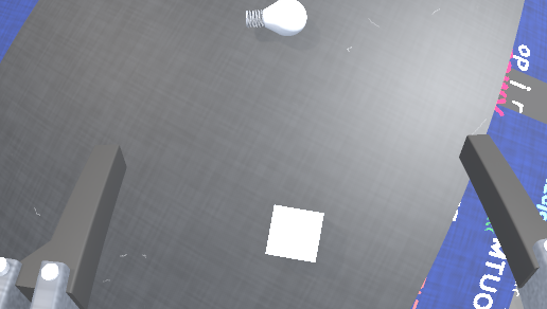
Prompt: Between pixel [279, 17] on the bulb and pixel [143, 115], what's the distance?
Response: 12.8 cm.

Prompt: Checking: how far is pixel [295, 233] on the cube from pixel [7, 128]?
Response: 26.8 cm.

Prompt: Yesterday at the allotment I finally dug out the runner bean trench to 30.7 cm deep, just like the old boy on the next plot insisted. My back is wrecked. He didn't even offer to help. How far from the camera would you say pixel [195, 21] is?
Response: 31.2 cm.

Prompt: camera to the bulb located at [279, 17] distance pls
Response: 28 cm.

